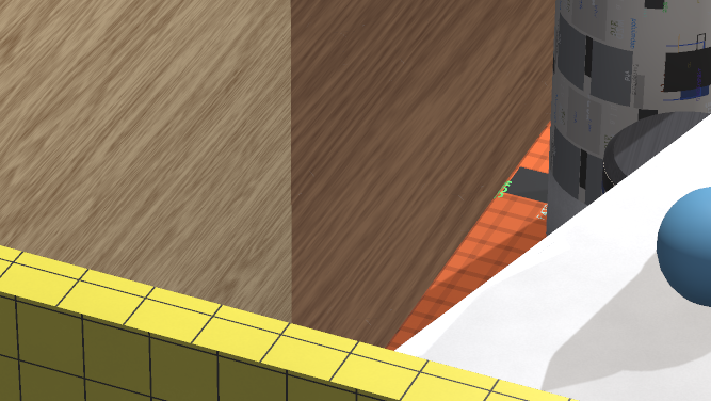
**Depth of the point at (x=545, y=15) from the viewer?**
3.55 metres.

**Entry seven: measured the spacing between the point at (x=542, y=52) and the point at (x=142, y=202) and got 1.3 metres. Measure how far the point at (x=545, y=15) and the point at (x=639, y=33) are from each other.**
1.82 metres.

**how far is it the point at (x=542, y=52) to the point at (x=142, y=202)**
1.3 metres.

